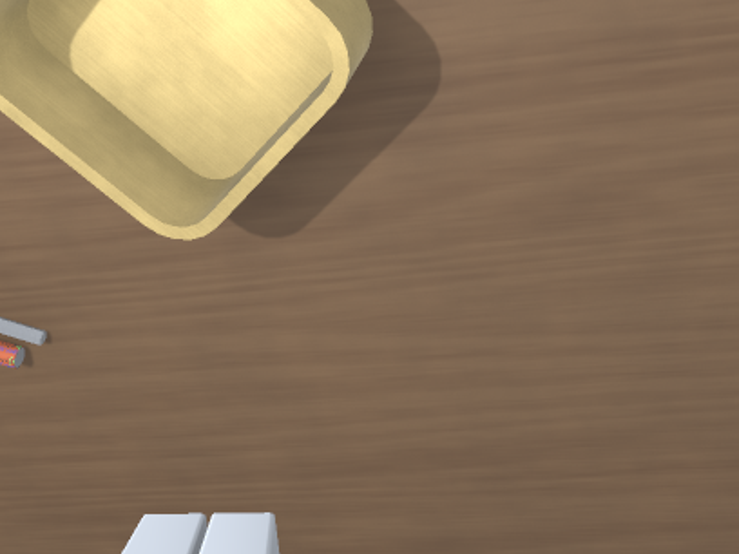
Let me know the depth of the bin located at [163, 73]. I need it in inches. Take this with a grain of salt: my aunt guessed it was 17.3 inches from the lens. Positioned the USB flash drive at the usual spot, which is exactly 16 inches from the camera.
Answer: Approximately 19.1 inches
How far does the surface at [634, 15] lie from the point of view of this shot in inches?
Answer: Approximately 16.9 inches
